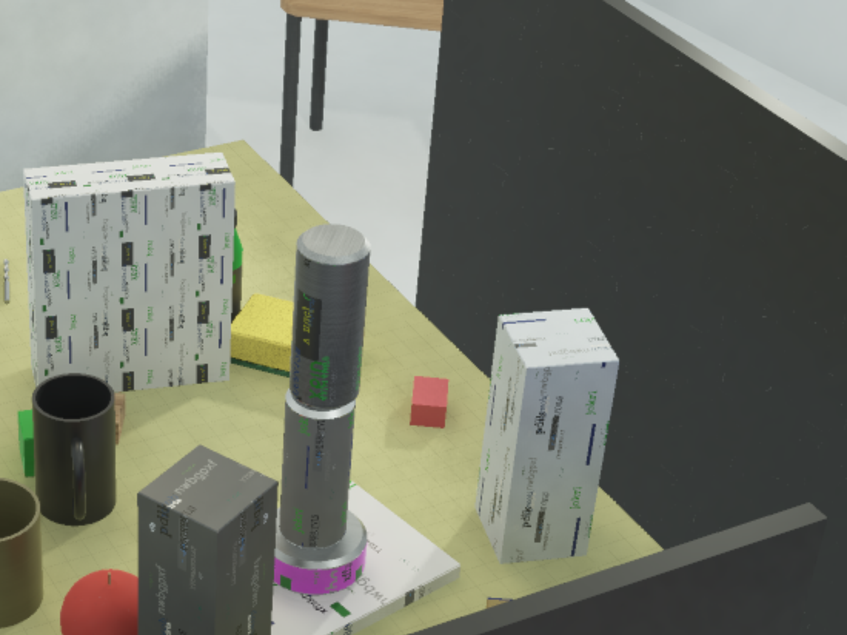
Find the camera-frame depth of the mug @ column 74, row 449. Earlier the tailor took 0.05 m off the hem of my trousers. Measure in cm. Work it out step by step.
Real size ≈ 12.7 cm
Edge pixels: (73, 373), (73, 524)
Size in pixels = 524 - 373 = 151 px
Focal length ≈ 1950 px
Distance = focal length · real size / size in pixels = 1950 · 12.7 / 151 = 164.0 cm
